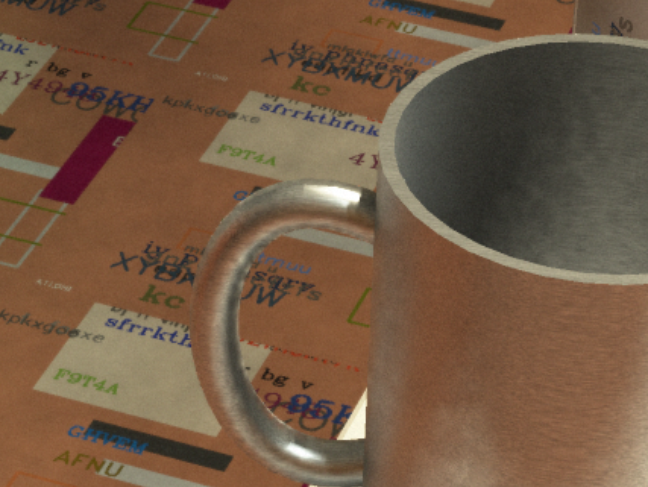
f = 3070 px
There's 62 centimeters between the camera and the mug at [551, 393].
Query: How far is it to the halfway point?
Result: 31 centimeters
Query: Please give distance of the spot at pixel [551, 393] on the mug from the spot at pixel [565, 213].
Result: 9 centimeters
